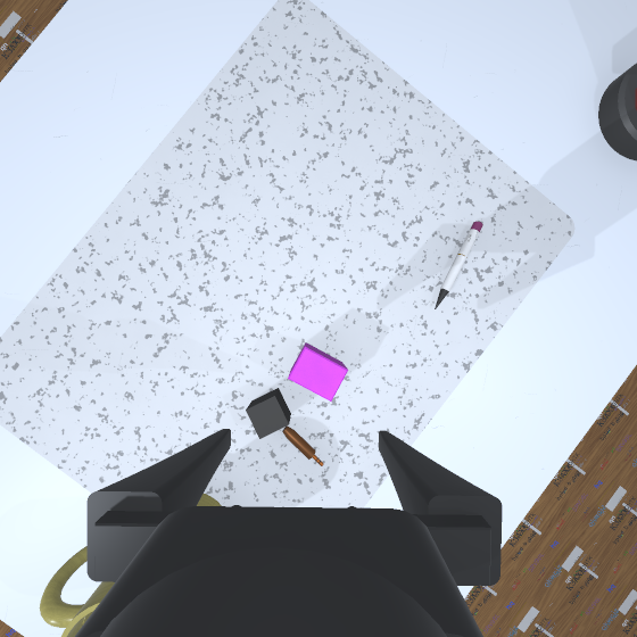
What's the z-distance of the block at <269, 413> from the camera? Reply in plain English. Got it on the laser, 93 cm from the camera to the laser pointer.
The block at <269, 413> has a depth from the camera of 23.3 cm.
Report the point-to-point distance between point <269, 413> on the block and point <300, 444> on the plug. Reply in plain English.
A straight line from point <269, 413> on the block to point <300, 444> on the plug would be 4.7 cm long.
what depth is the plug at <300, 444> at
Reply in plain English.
The depth of the plug at <300, 444> is 25.2 cm.
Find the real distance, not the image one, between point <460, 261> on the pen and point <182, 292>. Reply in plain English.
The Euclidean distance from point <460, 261> on the pen to point <182, 292> measures 26.1 cm.
